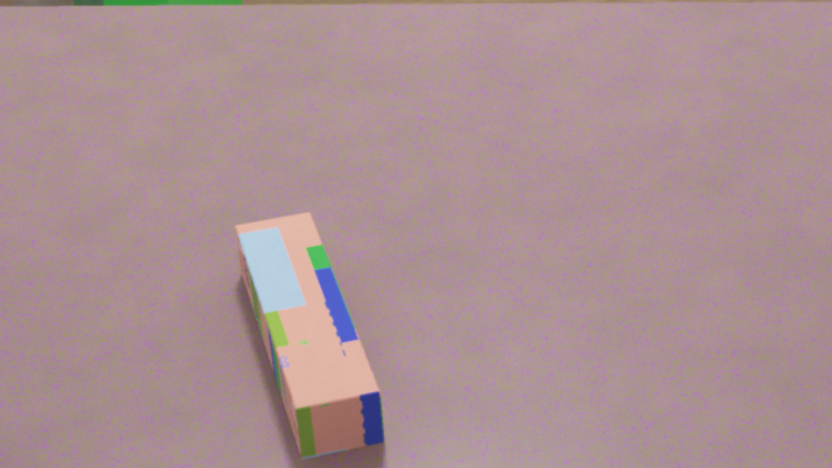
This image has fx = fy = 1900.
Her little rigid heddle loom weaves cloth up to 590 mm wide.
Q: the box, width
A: about 53 mm
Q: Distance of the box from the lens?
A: about 1115 mm
